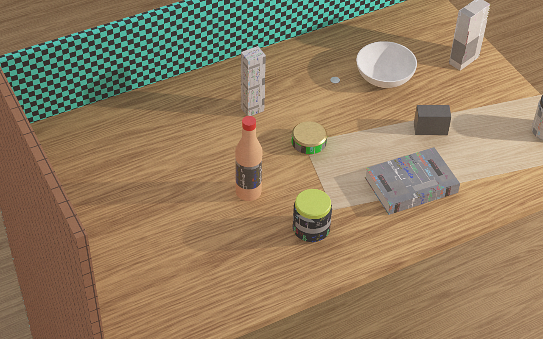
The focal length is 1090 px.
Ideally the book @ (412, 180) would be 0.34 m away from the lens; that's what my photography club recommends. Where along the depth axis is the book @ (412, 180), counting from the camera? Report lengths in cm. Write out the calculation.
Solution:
Actual size ≈ 18.8 cm
Edges: (374, 192), (449, 168)
Apparent size = √((449 − 374)² + (192 − 168)²) = 79 px
Depth = focal length × actual size / apparent size = 1090 × 18.8 / 79 = 259.4 cm
